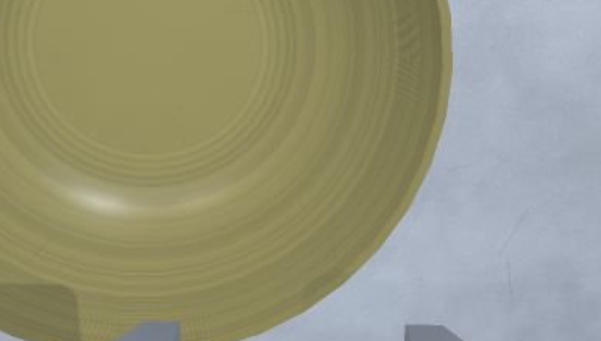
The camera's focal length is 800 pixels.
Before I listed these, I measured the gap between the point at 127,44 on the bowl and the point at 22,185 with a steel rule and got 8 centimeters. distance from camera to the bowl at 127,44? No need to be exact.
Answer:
~36 centimeters.
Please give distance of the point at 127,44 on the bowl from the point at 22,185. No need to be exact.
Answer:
8 centimeters.
